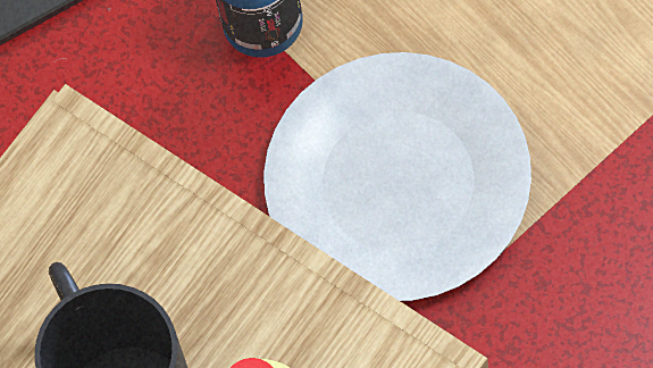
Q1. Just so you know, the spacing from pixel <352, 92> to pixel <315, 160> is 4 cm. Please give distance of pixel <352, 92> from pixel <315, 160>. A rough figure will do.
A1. Straight line: 4 cm.

